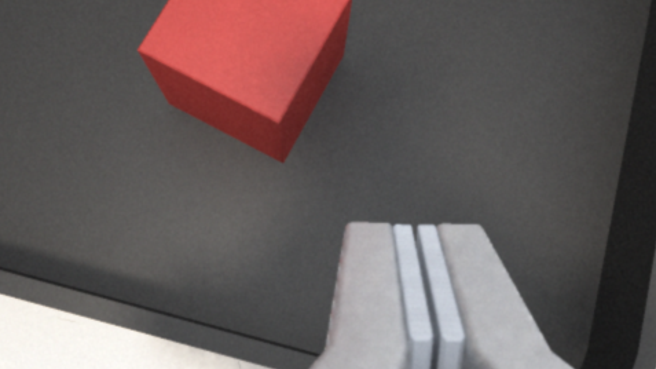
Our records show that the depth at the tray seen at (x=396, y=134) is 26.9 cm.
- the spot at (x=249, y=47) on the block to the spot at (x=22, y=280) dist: 10.7 cm.
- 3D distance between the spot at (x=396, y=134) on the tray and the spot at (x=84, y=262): 13.5 cm.
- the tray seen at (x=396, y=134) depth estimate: 26.9 cm.
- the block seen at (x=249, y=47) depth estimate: 21.7 cm.
